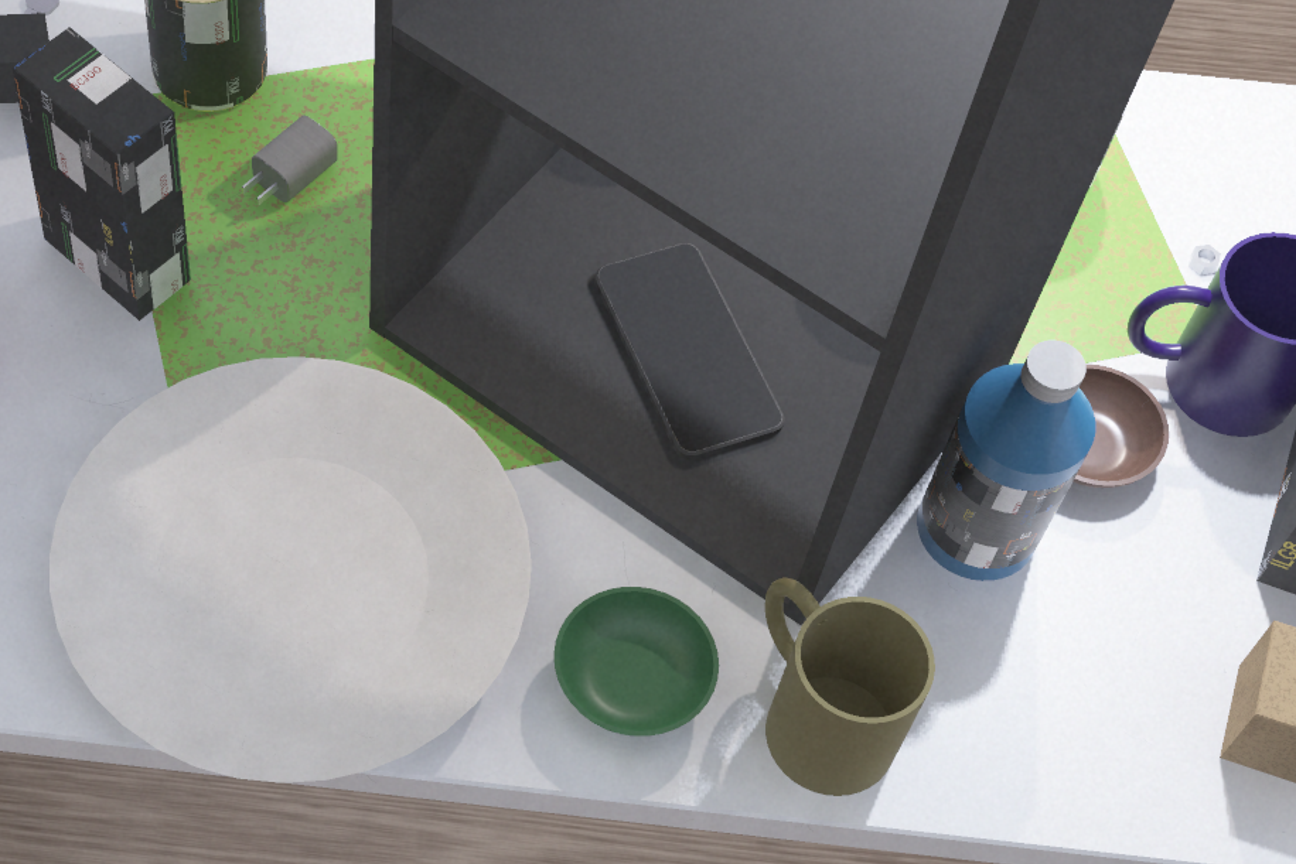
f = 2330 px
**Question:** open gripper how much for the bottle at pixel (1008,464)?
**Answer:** roughly 0.07 m

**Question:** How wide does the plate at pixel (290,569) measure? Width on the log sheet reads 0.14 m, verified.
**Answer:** 0.14 m

